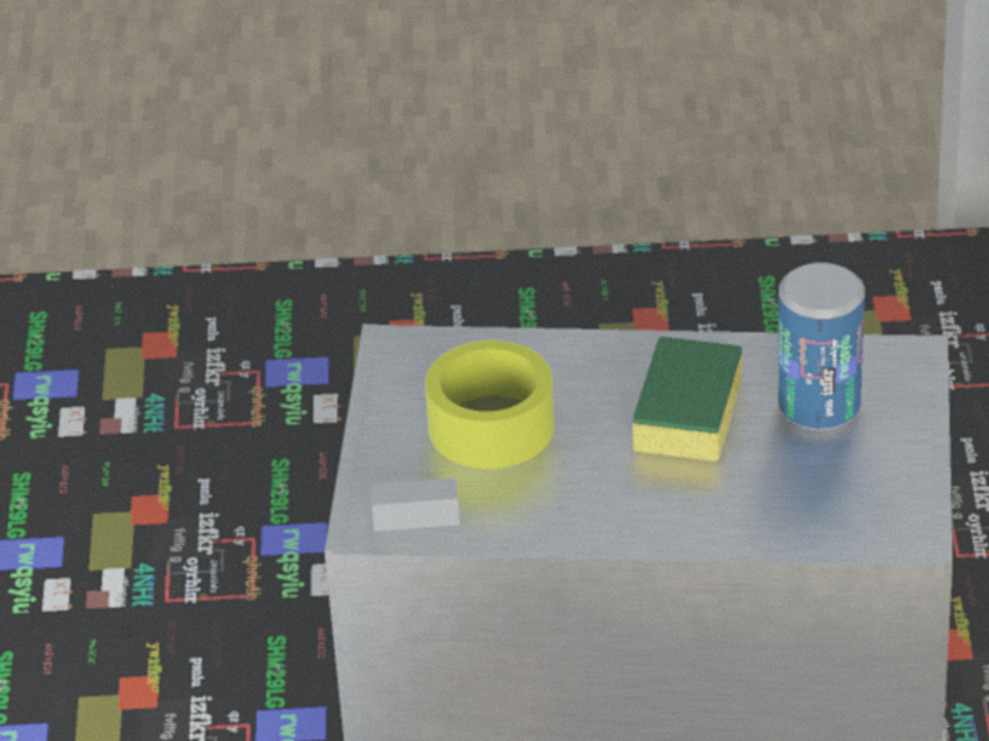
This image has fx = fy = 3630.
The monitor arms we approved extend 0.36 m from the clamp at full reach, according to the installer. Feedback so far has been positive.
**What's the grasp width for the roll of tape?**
Somewhere near 0.1 m.

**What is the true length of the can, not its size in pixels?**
My estimate is 0.13 m.

